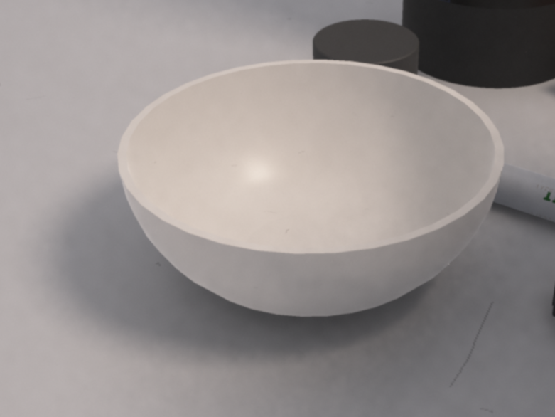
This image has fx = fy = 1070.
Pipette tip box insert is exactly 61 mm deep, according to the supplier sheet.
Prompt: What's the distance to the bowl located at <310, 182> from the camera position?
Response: approx. 423 mm

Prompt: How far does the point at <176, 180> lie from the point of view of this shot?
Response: approx. 400 mm

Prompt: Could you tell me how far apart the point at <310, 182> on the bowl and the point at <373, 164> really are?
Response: approx. 26 mm

